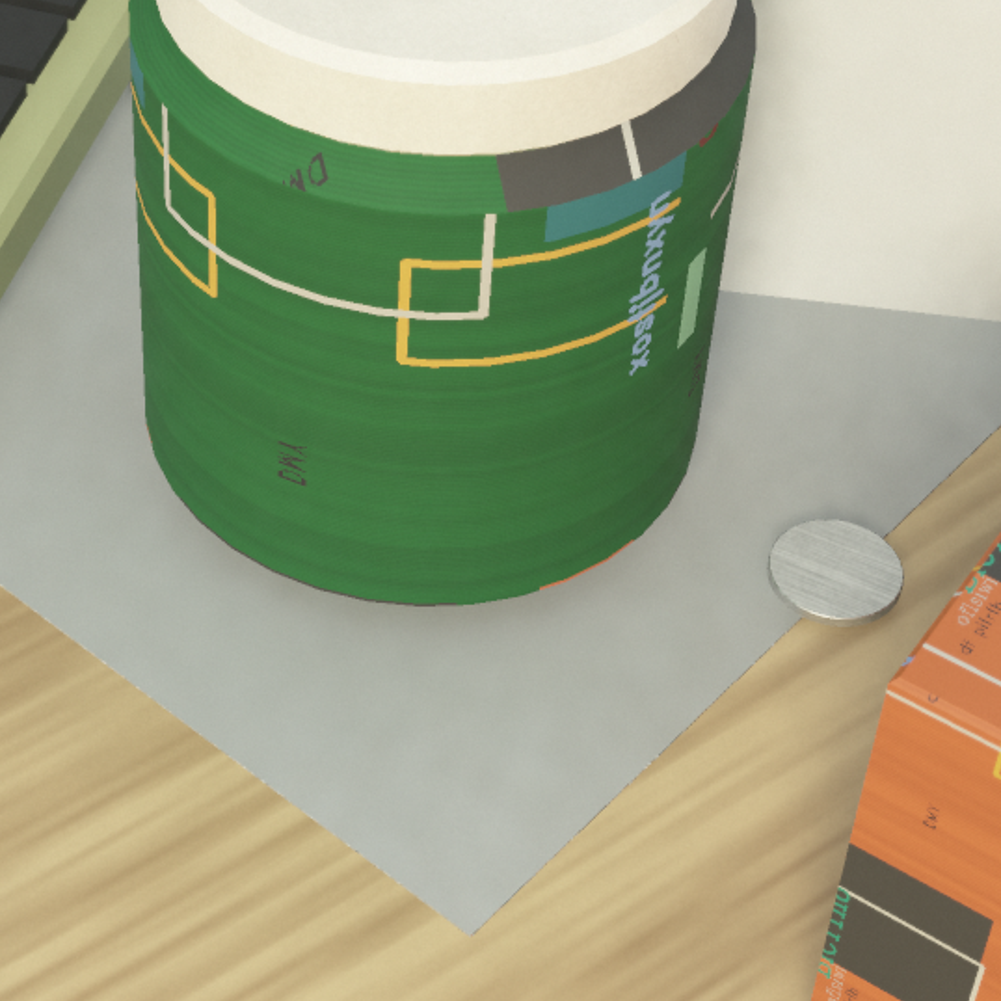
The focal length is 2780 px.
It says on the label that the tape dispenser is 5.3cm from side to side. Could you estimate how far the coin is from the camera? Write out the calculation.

True size ≈ 2.0 cm
Opposite edges: (768, 559), (901, 586)
Apparent size = sqrt((901 - 768)^2 + (586 - 559)^2) = 136 px
Distance = focal length * true size / apparent size = 2780 * 2.0 / 136 = 40.9 cm
